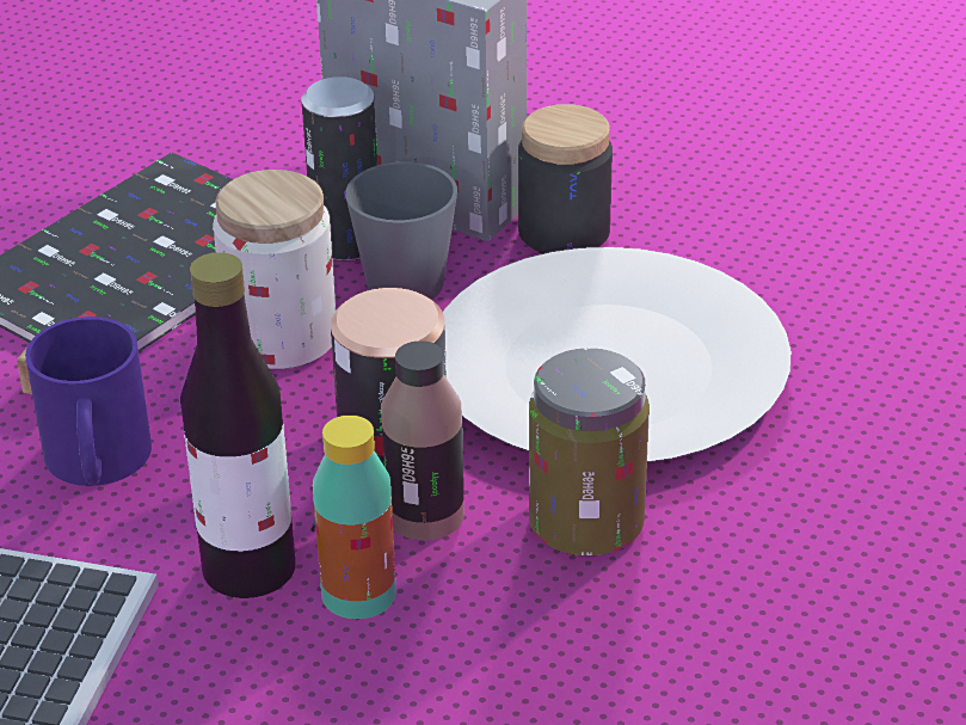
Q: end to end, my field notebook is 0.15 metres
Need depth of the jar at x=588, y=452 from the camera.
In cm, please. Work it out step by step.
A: Real span ≈ 13.1 cm
Edge pixels: (589, 348), (589, 555)
Span in the image = 555 − 348 = 207 px
Focal length ≈ 2160 px
Depth = focal length × real span ÷ span in the image = 2160 × 13.1 ÷ 207 = 136.7 cm
